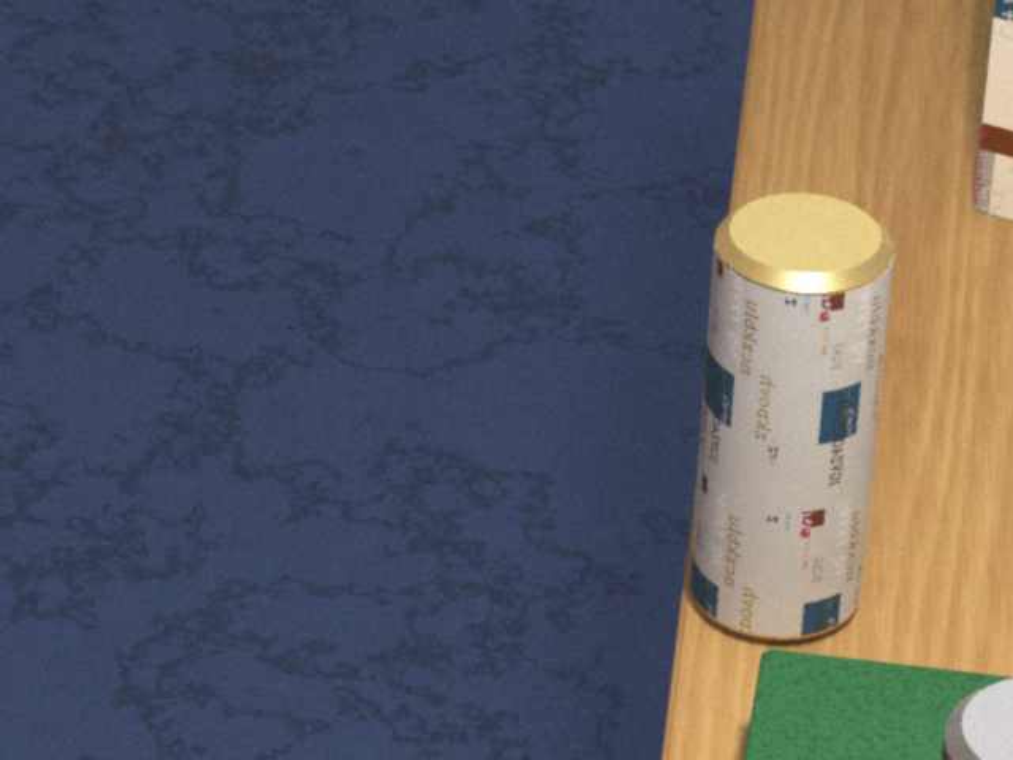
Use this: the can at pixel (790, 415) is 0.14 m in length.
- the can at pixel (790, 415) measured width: 0.05 m.
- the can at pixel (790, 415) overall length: 0.14 m.
